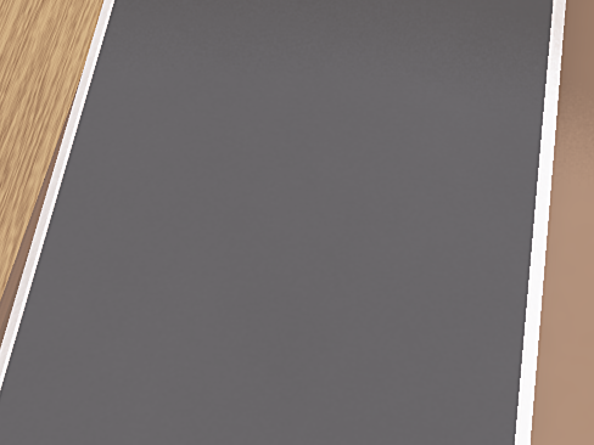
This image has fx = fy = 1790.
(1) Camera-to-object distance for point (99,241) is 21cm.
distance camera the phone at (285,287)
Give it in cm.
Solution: 20.6 cm.
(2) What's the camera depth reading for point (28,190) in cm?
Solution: 122 cm.
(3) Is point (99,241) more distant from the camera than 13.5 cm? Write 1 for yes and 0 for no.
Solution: 1
